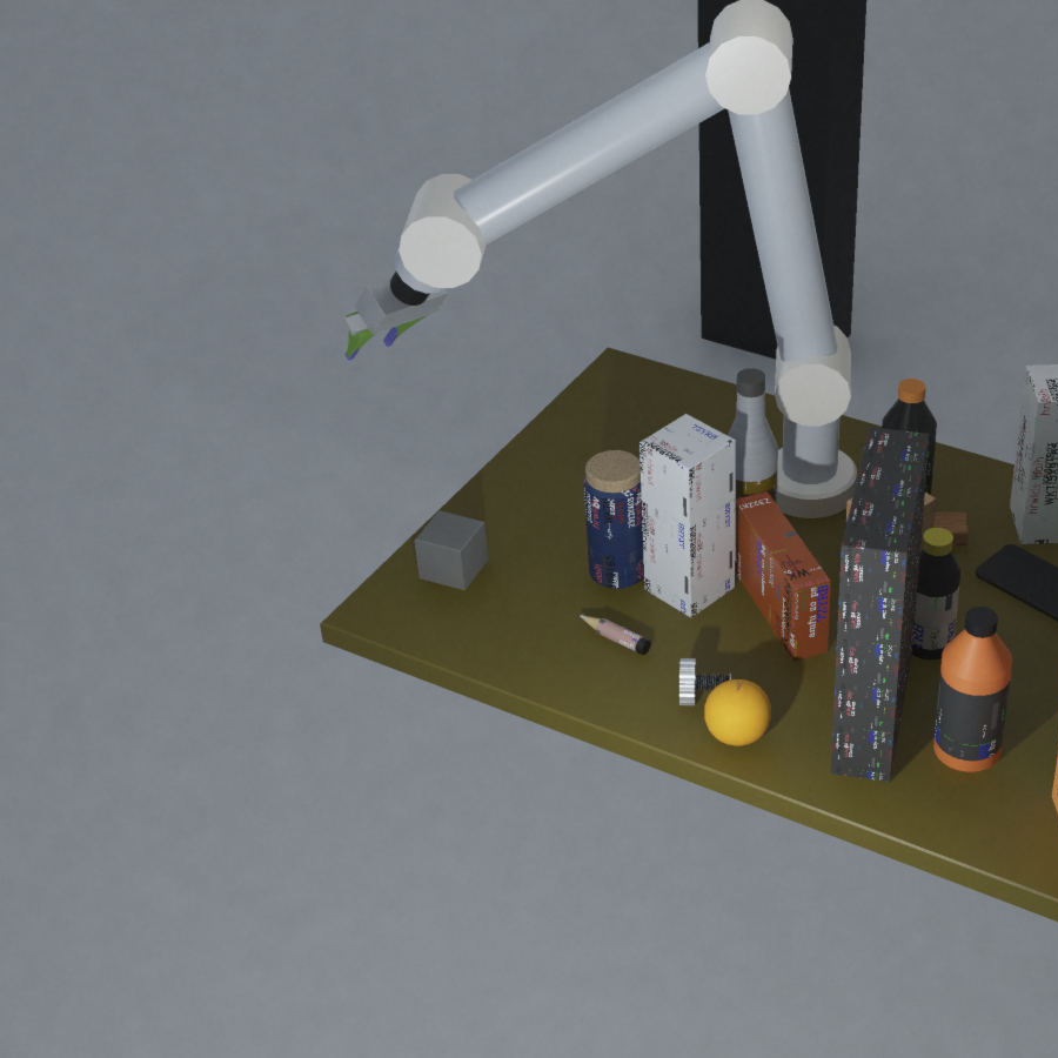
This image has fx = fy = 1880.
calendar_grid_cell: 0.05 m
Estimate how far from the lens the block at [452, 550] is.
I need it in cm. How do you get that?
Physical size: about 8.5 cm
Opposite edges: (415, 541), (487, 559)
Size in the image = sqrt((487 - 415)^2 + (559 - 541)^2) = 74 px
Depth = focal length * physical size / size in the image = 1880 * 8.5 / 74 = 215.9 cm
